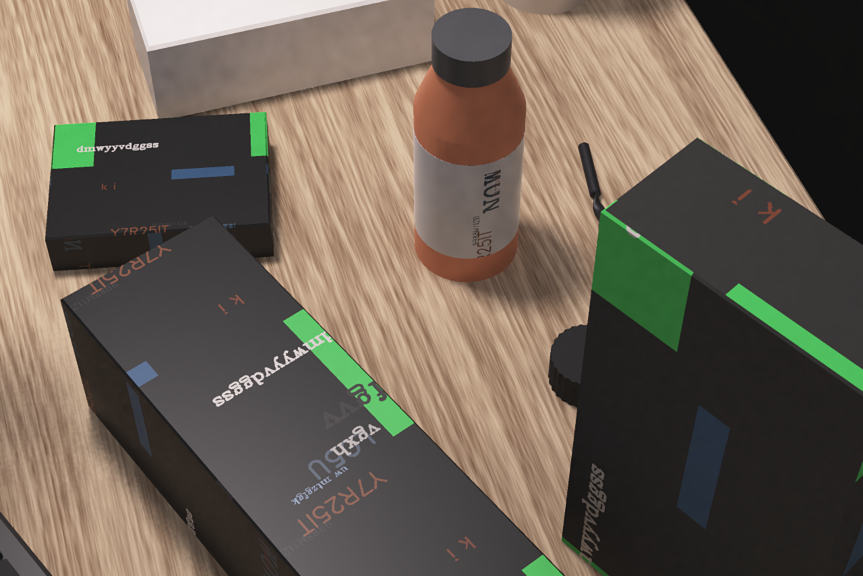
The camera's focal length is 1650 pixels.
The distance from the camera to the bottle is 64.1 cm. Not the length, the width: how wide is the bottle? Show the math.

Distance from the camera = 64.1 cm, as given
Edges: (413, 145), (524, 145)
Apparent size = 524 - 413 = 111 px
Actual size = distance from the camera · apparent size / focal length = 64.1 · 111 / 1650 = 4.3 cm
